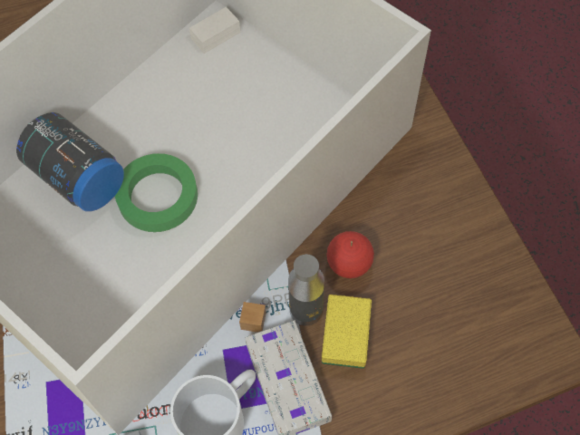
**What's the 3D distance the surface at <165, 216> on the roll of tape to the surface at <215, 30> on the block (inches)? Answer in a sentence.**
The surface at <165, 216> on the roll of tape and the surface at <215, 30> on the block are 12.9 inches apart.

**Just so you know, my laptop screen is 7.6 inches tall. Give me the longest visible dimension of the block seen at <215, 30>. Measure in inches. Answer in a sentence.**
The true length of the block seen at <215, 30>, not its pixel size, is 2.9 inches.

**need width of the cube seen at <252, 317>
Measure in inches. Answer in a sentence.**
Width-wise, the cube seen at <252, 317> comes in at 1.2 inches.

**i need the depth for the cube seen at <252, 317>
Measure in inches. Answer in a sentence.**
The cube seen at <252, 317> sits 42.8 inches from the camera.

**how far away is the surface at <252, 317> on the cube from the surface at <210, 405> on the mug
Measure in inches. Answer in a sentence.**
The direct distance between the surface at <210, 405> on the mug and the surface at <252, 317> on the cube works out to 4.8 inches.

